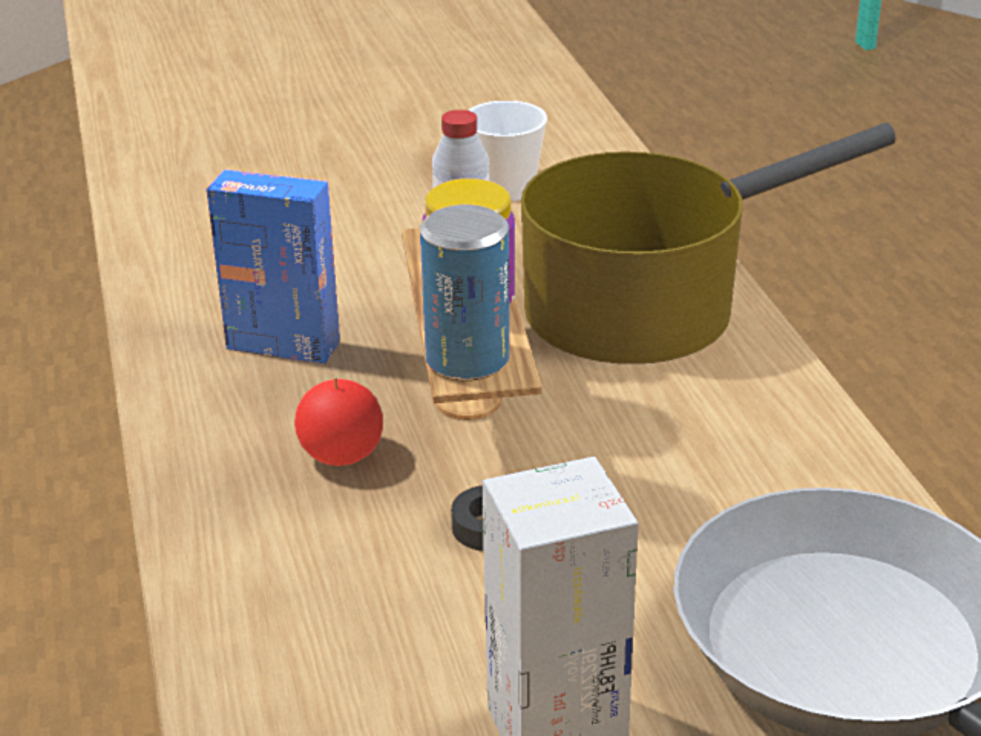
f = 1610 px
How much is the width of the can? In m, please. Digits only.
0.063
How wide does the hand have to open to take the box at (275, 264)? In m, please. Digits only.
0.105
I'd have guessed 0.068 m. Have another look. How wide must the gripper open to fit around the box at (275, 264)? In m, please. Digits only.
0.105
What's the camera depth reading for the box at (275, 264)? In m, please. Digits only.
1.405
